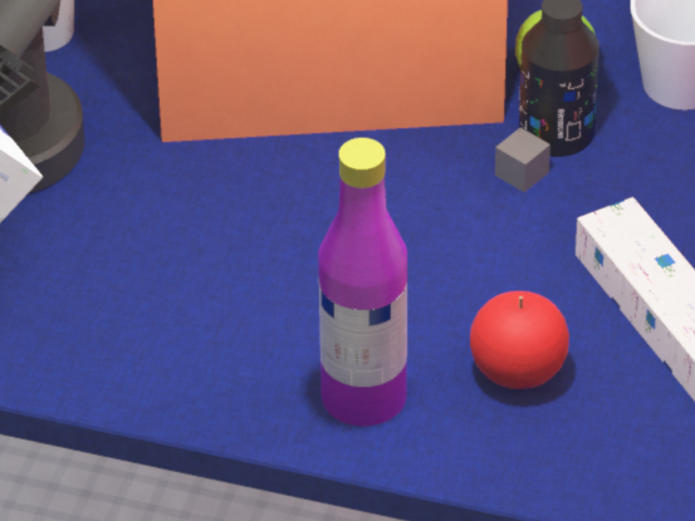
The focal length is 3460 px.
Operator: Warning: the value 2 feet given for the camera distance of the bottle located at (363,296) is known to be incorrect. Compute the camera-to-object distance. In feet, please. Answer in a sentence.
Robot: In camera coordinates, the bottle located at (363,296) has a depth of 7.6 feet.
